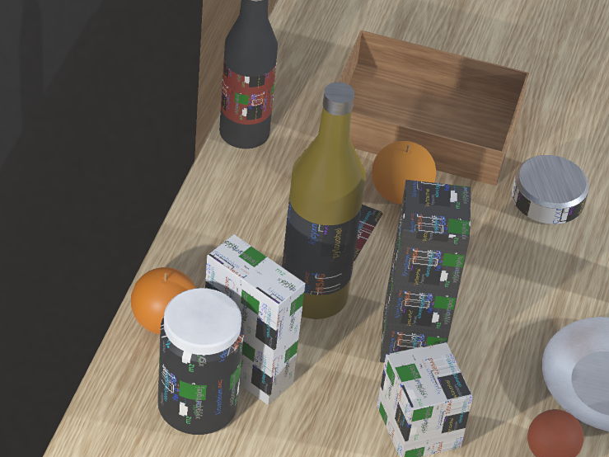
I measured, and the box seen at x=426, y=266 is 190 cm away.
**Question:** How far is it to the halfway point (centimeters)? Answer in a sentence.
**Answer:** That comes to 95 cm.

